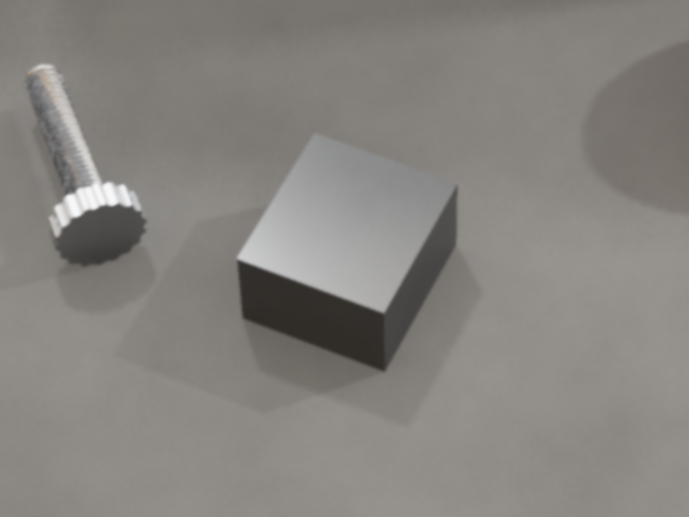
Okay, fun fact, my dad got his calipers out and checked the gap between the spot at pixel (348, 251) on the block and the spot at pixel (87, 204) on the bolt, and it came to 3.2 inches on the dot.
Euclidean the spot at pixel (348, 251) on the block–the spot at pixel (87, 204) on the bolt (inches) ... 3.2
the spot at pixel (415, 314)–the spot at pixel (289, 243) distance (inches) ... 1.9
